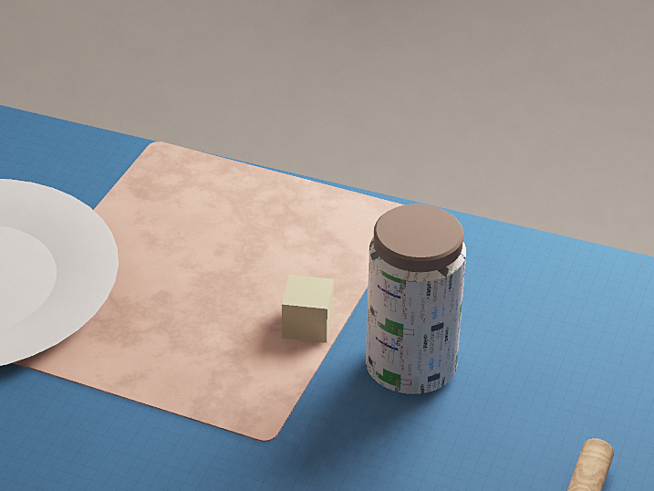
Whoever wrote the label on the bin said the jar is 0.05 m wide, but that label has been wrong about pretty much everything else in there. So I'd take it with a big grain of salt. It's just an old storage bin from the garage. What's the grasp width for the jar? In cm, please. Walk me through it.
Distance from the camera ≈ 130.8 cm
Endpoints: (367, 295), (462, 302)
Size in pixels = √((462 − 367)² + (302 − 295)²) = 95 px
Focal length ≈ 1660 px
Real size = distance from the camera × size in pixels ÷ focal length = 130.8 × 95 ÷ 1660 = 7.5 cm
